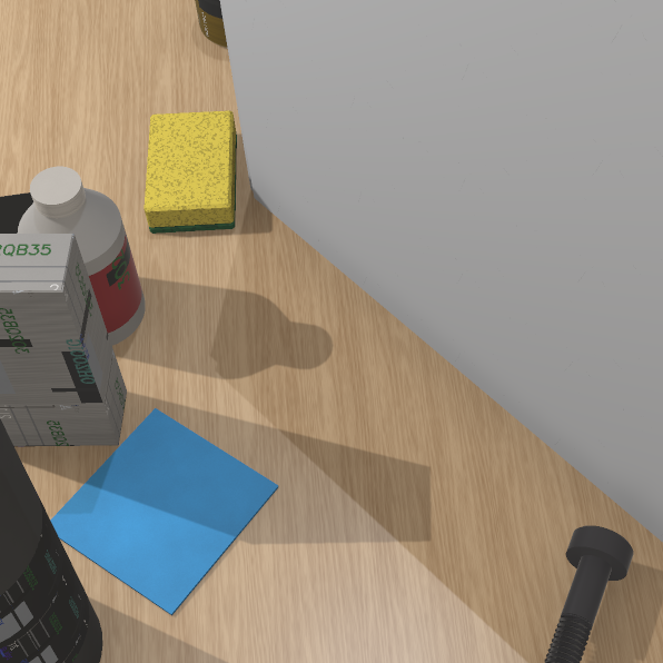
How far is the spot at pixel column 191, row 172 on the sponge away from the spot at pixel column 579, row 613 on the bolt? 16.4 in.
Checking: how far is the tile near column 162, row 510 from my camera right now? 33.2 in.
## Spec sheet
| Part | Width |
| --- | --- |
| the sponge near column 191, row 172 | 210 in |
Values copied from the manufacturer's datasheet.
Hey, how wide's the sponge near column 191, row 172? Roughly 2.4 in. The 210 in figure must have the wrong number or unit.
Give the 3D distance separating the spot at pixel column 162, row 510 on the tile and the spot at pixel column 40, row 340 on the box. 5.5 in.
